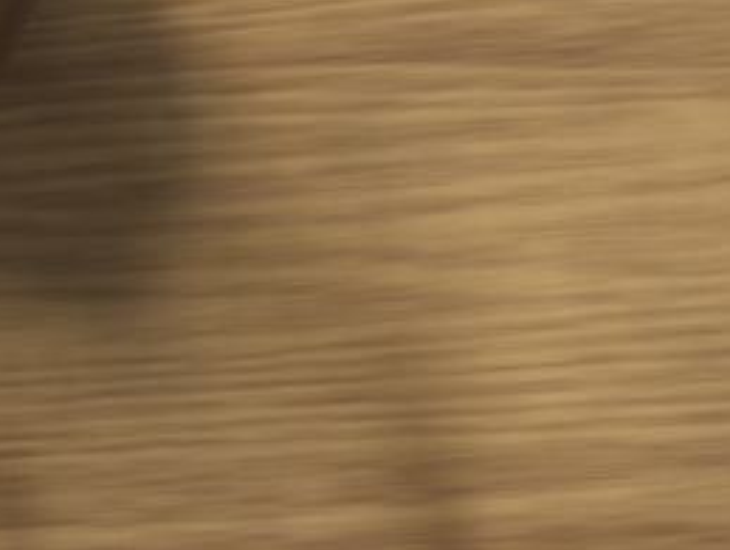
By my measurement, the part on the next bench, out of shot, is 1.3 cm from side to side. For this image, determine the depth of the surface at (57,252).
Around 21 cm
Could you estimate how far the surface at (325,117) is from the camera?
Around 21 cm
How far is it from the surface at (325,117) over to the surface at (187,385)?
Around 6 cm
